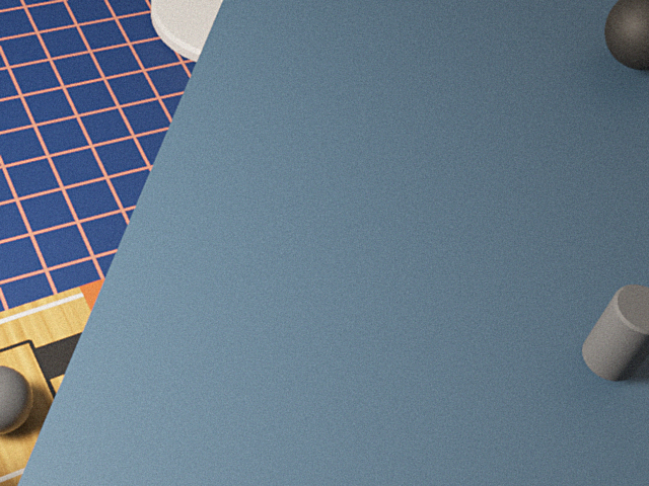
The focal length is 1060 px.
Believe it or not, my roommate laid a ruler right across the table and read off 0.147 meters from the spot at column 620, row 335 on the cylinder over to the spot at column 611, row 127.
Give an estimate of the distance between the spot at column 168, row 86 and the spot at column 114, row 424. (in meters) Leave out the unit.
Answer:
0.495
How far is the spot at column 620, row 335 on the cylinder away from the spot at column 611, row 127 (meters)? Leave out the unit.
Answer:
0.147
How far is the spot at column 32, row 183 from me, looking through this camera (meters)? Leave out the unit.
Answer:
0.742
